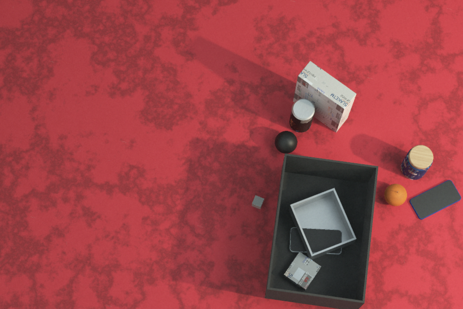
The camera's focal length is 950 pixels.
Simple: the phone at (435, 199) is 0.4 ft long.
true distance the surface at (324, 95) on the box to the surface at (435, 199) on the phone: 1.3 ft
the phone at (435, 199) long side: 0.4 ft
